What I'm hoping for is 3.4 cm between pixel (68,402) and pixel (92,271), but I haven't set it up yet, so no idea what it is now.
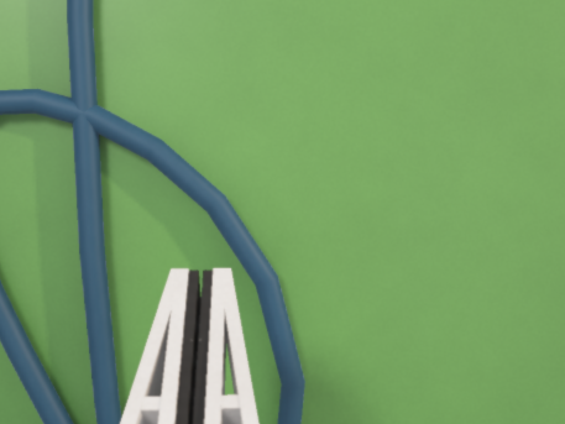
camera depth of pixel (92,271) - 18.1 cm
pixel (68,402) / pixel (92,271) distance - 3.7 cm
